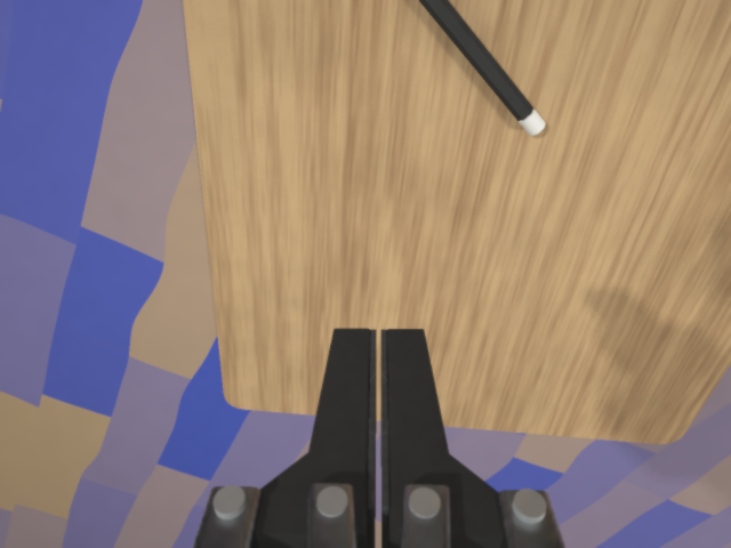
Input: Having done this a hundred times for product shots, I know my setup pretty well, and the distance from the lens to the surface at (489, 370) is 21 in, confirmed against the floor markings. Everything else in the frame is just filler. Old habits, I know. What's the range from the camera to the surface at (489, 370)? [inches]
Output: The answer is 21 in.
